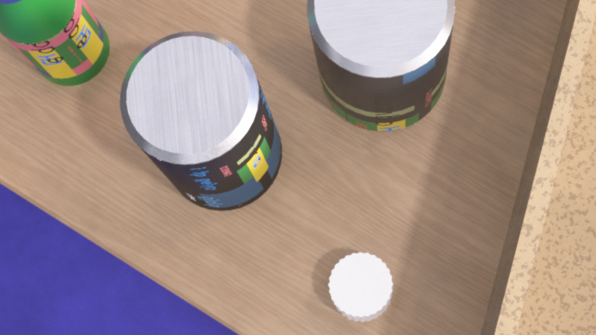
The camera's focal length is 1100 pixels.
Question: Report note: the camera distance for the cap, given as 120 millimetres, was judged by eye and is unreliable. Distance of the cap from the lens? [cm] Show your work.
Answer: Physical size ≈ 3.3 cm
Edge pixels: (329, 287), (392, 287)
Size in pixels = 392 - 329 = 63 px
Depth = focal length × physical size / size in pixels = 1100 × 3.3 / 63 = 57.6 cm
